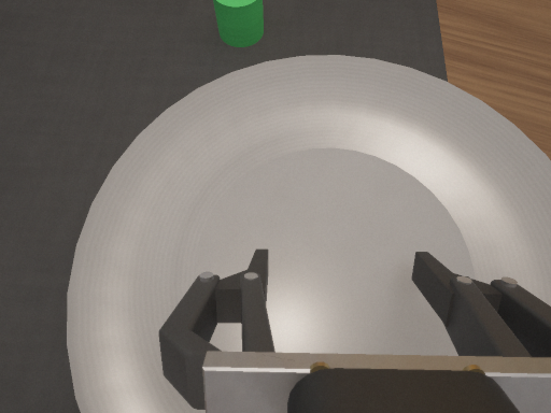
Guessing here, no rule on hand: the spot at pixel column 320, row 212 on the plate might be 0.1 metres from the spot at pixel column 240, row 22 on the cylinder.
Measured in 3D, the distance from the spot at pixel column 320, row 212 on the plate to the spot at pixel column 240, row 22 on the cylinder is 0.11 metres.
